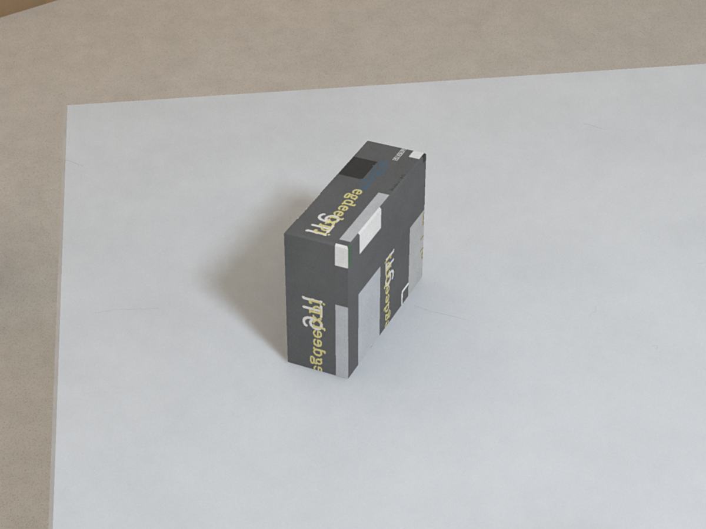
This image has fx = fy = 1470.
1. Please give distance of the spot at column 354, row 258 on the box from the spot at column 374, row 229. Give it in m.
0.021 m.
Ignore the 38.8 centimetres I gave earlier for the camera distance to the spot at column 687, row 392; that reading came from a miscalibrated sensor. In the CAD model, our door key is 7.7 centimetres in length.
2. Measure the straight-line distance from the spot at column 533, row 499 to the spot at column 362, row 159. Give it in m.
0.174 m.
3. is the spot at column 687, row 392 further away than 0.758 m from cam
Nope.
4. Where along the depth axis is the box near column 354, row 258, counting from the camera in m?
0.604 m.
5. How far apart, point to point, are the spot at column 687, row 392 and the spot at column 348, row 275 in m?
0.154 m.
